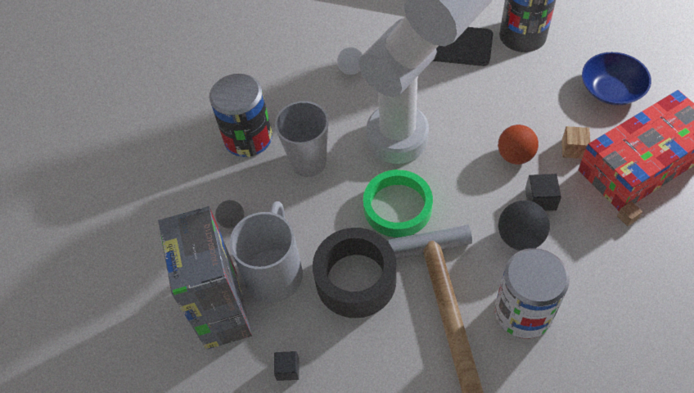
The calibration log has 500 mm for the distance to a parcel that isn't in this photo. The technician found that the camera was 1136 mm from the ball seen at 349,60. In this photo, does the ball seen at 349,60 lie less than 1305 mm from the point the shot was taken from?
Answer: yep
